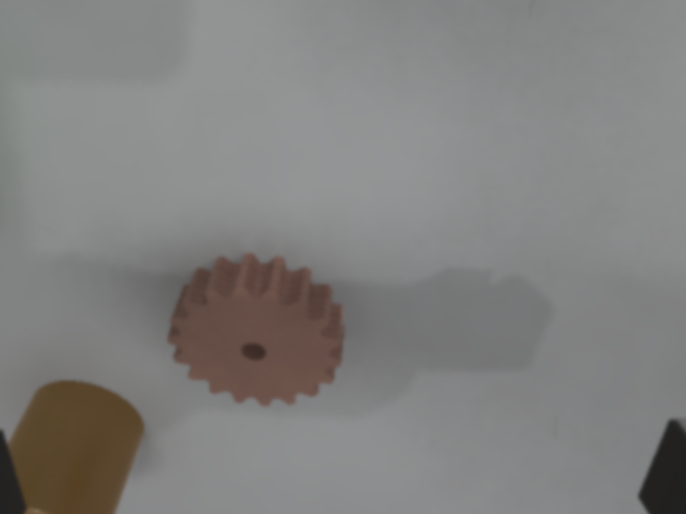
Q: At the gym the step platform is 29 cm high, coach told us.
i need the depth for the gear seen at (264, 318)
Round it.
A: Around 17 cm.
